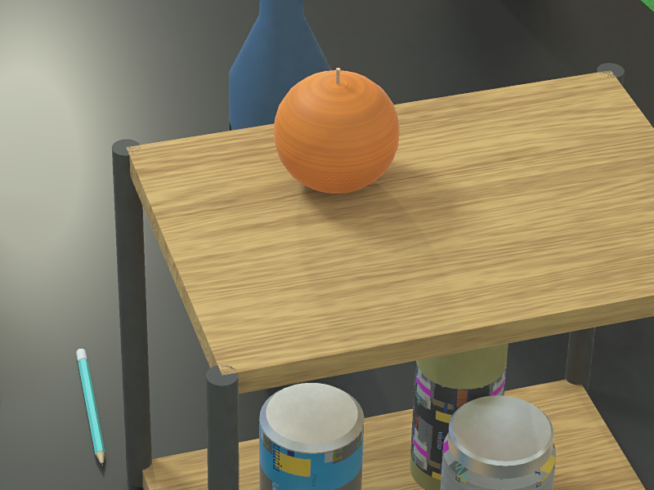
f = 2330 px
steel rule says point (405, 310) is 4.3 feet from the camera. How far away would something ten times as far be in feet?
That would be 43 feet.
